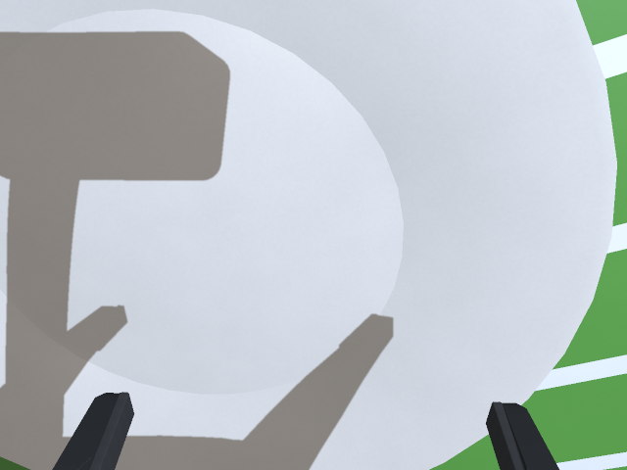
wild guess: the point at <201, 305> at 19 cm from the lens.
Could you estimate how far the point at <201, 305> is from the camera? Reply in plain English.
The point at <201, 305> has a depth from the camera of 15.9 cm.
